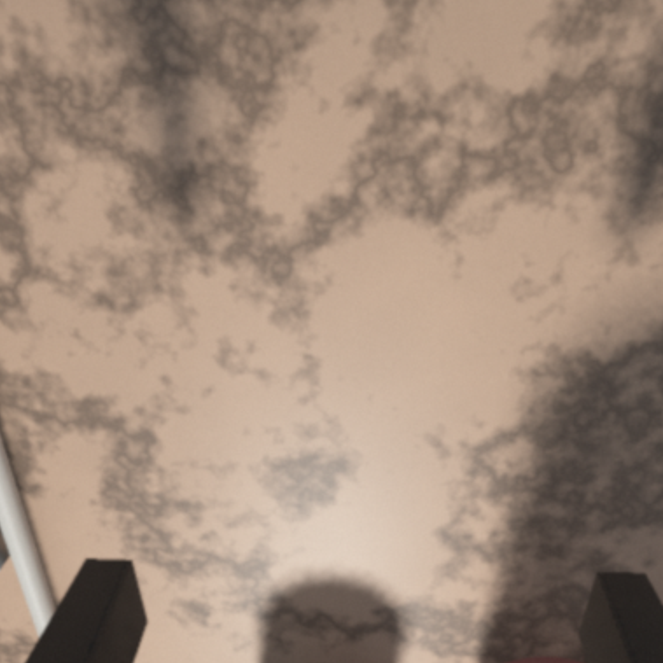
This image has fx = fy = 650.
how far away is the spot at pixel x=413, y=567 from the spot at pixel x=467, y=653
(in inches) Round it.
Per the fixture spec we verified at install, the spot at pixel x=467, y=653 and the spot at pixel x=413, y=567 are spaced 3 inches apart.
From the spot at pixel x=467, y=653 to the spot at pixel x=413, y=567 it is 3 inches.
